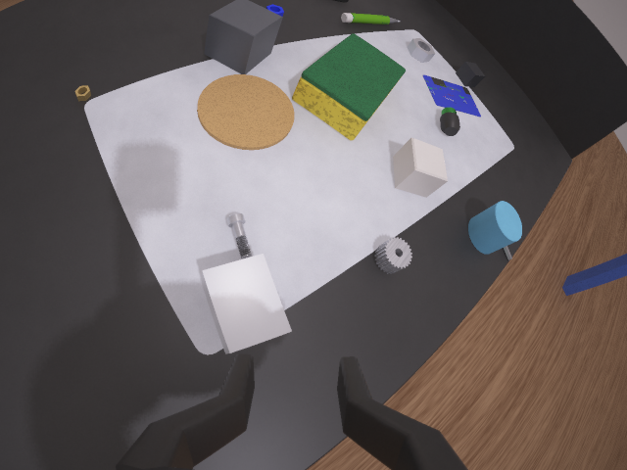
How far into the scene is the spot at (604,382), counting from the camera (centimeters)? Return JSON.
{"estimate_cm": 126.8}

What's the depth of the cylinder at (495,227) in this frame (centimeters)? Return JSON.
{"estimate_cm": 28.4}

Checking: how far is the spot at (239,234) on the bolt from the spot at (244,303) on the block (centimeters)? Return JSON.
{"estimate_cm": 5.4}

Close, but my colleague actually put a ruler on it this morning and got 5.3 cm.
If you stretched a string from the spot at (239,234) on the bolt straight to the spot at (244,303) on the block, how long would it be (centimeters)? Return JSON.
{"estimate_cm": 5.3}

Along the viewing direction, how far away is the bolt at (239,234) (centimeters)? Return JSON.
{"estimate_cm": 21.9}

